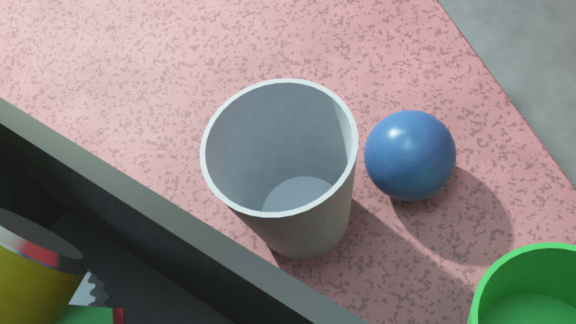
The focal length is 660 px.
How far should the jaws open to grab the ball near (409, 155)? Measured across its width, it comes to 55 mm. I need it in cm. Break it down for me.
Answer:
Real size = 5.5 cm (your figure)
So the width is 5.5 cm.
